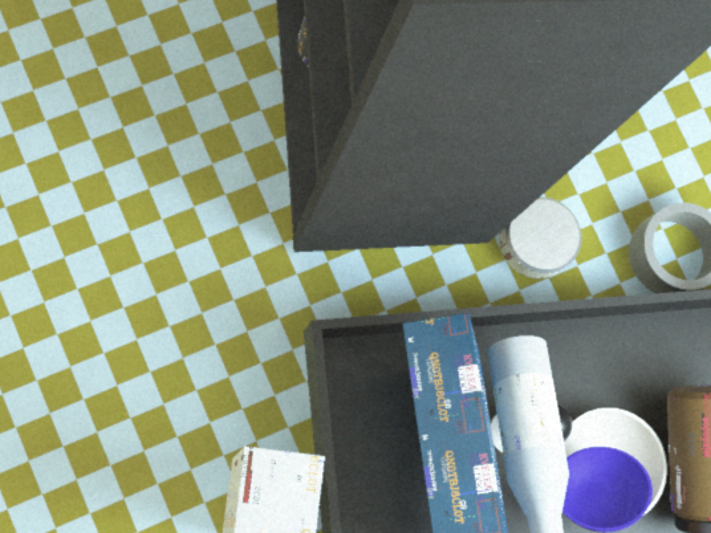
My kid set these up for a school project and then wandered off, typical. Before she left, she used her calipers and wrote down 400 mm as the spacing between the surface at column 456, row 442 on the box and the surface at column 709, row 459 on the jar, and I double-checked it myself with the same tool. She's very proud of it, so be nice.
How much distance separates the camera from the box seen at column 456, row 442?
Approx. 1535 mm

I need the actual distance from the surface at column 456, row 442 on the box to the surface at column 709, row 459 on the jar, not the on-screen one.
400 mm

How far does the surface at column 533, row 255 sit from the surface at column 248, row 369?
Approx. 424 mm

